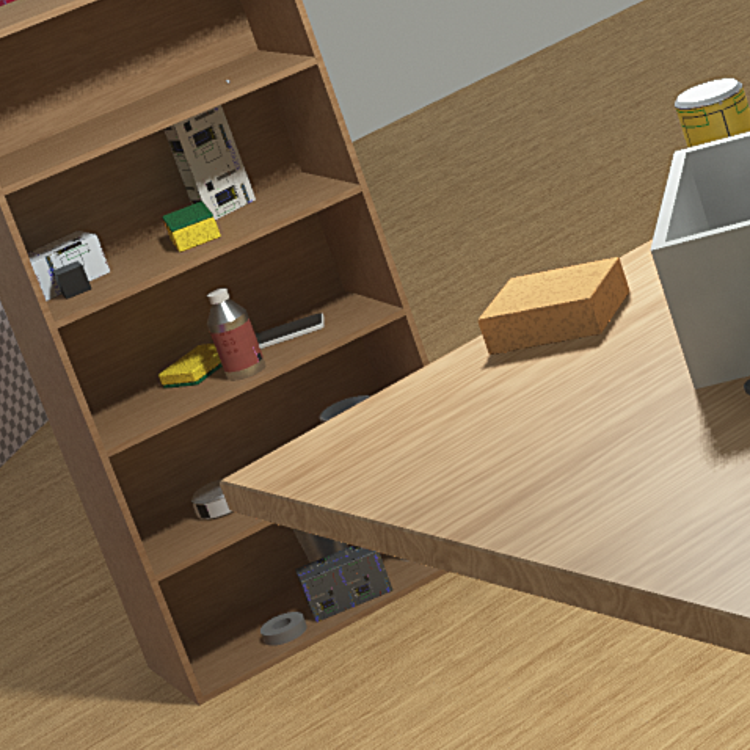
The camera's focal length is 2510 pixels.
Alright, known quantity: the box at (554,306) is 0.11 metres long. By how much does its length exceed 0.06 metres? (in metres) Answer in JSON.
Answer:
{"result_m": 0.05}
